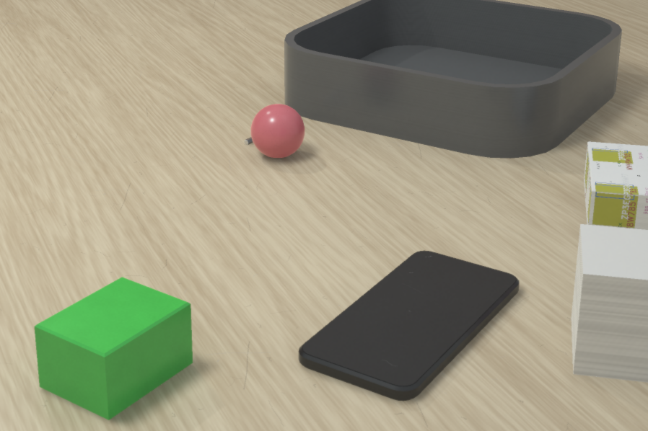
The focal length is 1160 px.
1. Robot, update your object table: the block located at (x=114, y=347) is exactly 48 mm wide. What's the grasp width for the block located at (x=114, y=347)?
48 mm
